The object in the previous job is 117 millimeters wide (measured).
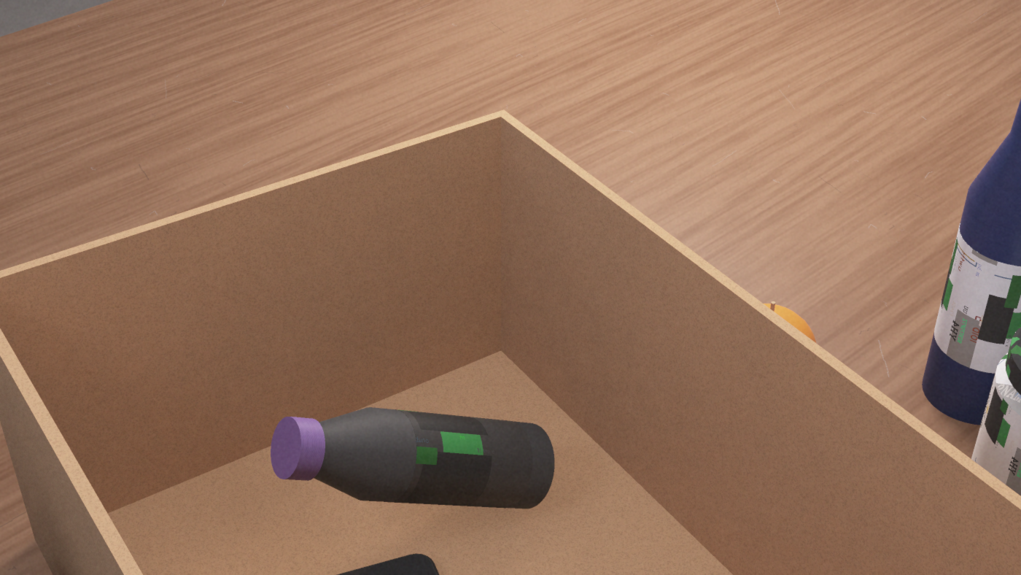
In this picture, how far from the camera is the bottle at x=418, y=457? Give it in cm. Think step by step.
Actual size ≈ 4.6 cm
Edges: (410, 503), (415, 411)
Size in the image = sqrt((415 - 410)^2 + (503 - 411)^2) = 92 px
Focal length ≈ 1360 px
Distance from the camera = focal length * actual size / size in the image = 1360 * 4.6 / 92 = 68.0 cm
